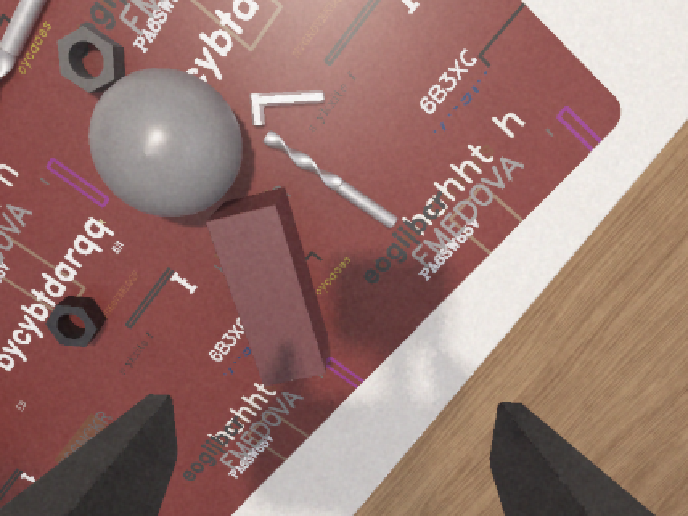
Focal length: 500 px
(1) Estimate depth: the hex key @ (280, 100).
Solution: about 251 millimetres
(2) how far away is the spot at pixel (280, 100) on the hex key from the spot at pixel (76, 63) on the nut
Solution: about 100 millimetres
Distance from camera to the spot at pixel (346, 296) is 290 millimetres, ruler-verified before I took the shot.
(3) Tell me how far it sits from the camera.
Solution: 290 millimetres
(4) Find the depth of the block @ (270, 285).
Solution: about 244 millimetres
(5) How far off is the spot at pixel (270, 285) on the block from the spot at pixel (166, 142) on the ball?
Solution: about 83 millimetres
